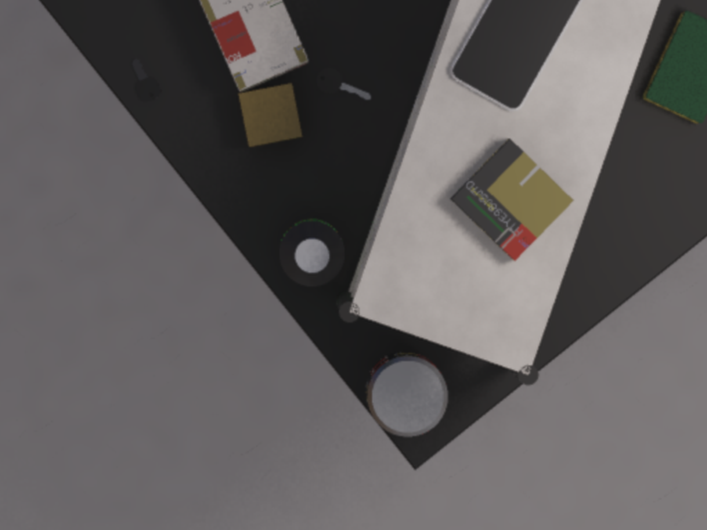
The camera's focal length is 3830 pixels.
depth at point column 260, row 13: 3.56 m
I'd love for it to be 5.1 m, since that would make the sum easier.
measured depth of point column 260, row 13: 3.56 m
